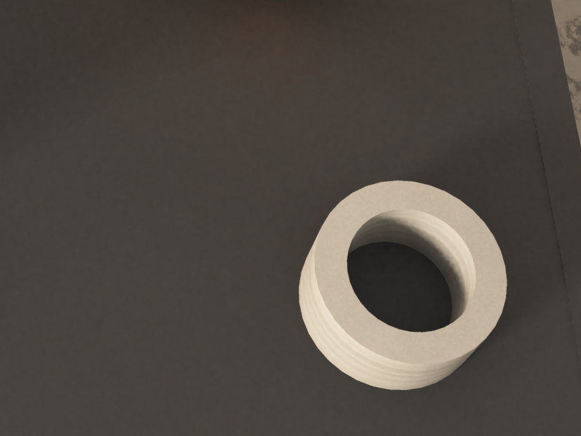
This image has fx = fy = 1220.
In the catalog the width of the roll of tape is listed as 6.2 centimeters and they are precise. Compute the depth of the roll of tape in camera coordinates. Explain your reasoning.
Physical size = 6.2 cm, as given
Opposite edges: (317, 236), (487, 335)
Size in the image = sqrt((487 - 317)^2 + (335 - 236)^2) = 197 px
Distance = focal length * physical size / size in the image = 1220 * 6.2 / 197 = 38.4 cm
